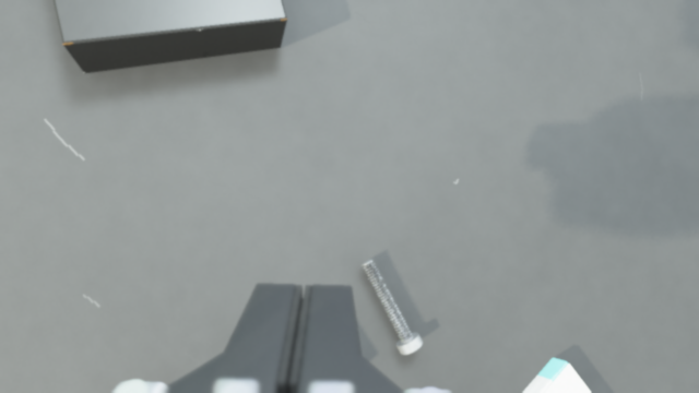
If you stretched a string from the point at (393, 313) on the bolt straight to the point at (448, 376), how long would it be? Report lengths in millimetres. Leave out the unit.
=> 43
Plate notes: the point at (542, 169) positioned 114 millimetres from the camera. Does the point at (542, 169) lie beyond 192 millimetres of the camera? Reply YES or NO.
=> NO.
